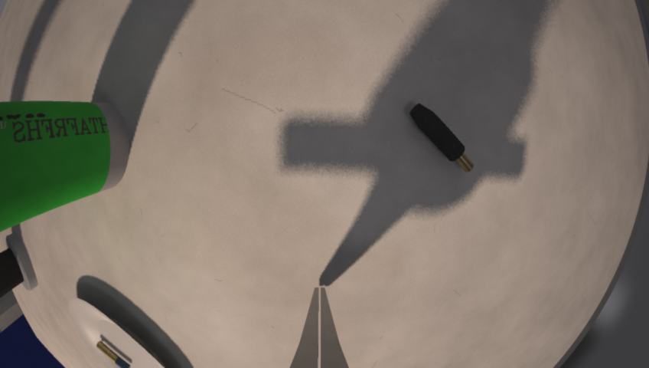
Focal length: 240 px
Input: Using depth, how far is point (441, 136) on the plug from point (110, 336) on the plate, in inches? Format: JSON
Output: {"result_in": 12.7}
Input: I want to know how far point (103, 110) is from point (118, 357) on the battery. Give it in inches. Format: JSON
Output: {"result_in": 9.9}
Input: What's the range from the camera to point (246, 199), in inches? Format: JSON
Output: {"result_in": 4.2}
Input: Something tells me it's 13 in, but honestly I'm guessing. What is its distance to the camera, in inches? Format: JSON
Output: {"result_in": 4.2}
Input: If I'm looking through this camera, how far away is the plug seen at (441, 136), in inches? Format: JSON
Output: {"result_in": 3.6}
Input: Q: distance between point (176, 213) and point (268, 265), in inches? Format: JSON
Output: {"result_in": 2.2}
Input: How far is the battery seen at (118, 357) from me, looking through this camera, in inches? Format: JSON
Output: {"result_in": 5.3}
